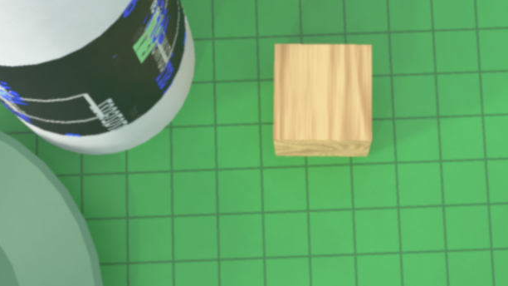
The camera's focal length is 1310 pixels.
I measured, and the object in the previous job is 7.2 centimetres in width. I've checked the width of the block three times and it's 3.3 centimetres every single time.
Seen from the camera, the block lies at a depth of 44.4 centimetres.
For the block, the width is 3.3 centimetres.
